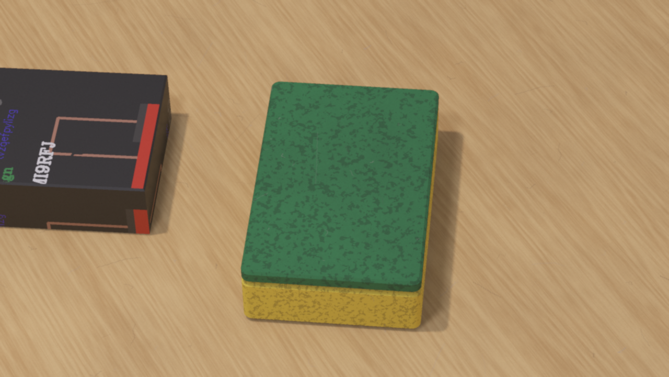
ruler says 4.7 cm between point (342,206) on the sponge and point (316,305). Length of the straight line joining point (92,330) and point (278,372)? 8.6 cm.
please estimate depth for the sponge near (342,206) 97.9 cm.
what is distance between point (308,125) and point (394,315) 10.5 cm.
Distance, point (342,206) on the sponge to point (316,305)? 4.7 cm.
